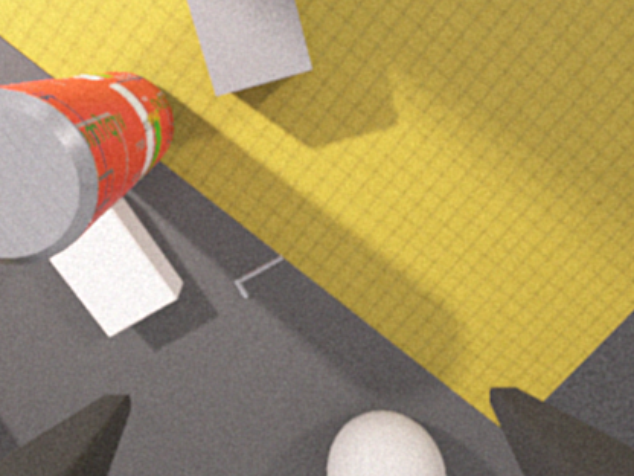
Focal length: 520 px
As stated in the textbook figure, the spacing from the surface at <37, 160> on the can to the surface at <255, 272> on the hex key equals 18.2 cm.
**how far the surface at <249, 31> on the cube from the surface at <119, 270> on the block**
15 cm

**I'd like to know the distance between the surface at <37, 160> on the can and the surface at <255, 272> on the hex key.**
18.2 cm

